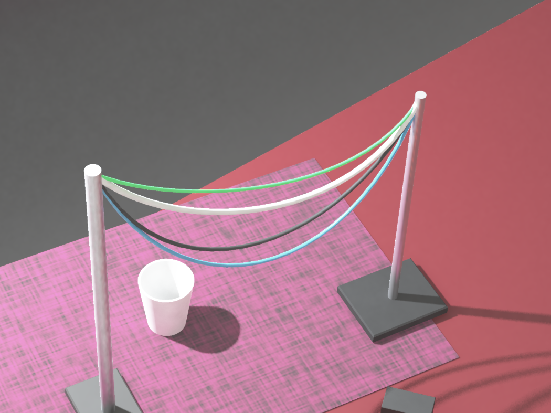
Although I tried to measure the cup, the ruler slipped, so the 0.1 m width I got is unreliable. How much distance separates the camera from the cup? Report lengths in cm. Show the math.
True span ≈ 6.3 cm
Endpoints: (141, 297), (190, 297)
Span in pixels = 190 - 141 = 49 px
Focal length ≈ 1630 px
Depth = focal length · true span / span in pixels = 1630 · 6.3 / 49 = 209.6 cm
